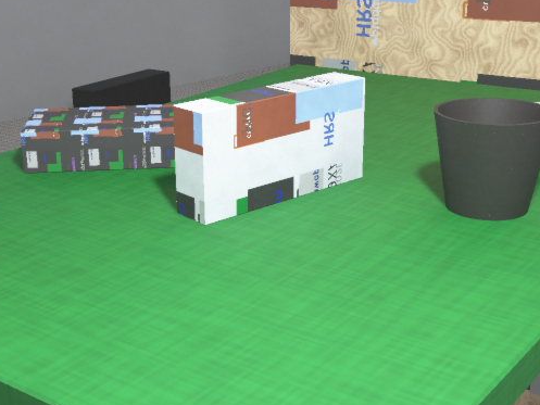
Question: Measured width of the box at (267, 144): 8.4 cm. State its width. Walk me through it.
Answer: Real size = 8.4 cm (your figure)
Answer: 8.4 cm
